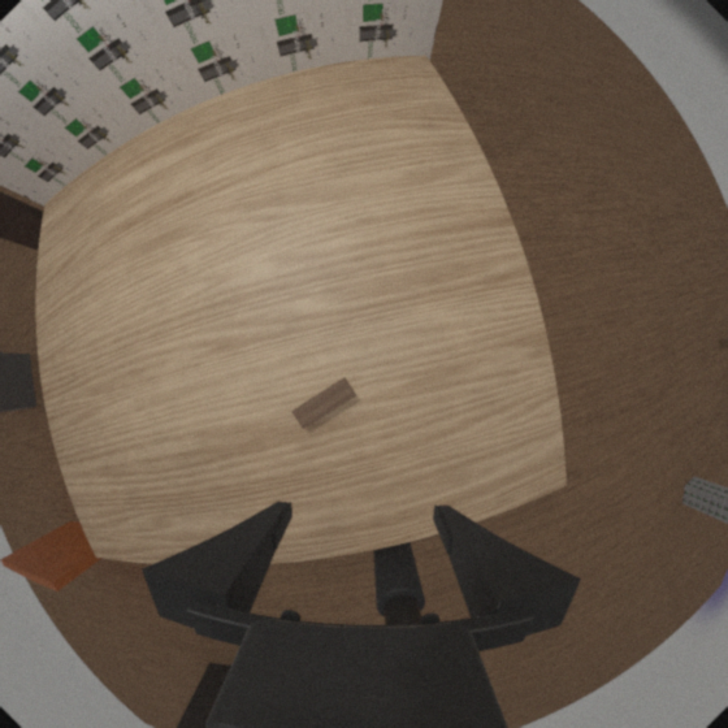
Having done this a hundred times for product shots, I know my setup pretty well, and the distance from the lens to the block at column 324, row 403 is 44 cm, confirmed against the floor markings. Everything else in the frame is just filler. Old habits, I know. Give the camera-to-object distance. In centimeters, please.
44 cm.
